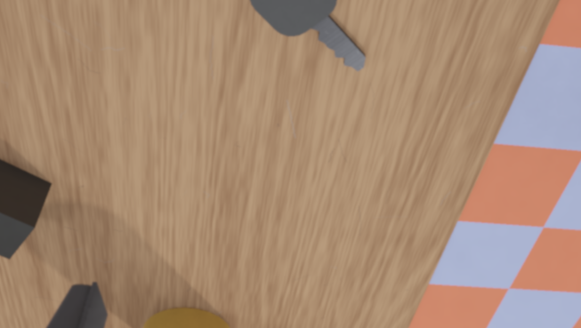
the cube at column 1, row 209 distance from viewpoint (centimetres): 24
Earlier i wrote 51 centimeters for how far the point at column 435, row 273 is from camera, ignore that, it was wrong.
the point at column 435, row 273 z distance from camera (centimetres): 31
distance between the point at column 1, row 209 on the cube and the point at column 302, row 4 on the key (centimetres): 14
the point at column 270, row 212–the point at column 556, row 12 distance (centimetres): 14
